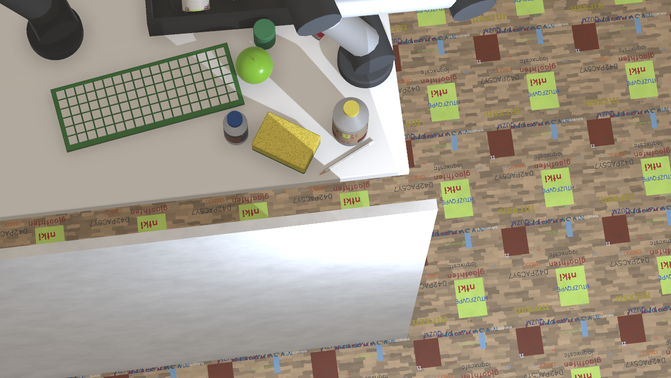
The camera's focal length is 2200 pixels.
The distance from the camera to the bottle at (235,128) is 4.2 m.
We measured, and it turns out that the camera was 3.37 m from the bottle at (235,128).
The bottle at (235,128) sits 3.37 m from the camera.
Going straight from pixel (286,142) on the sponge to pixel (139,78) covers 0.26 m.
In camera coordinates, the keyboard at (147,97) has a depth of 3.44 m.
